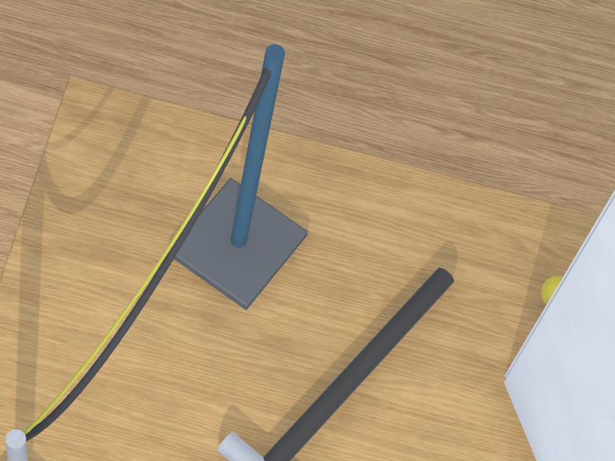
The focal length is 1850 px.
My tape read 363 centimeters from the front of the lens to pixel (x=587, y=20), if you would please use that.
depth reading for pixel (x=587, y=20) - 363 centimeters
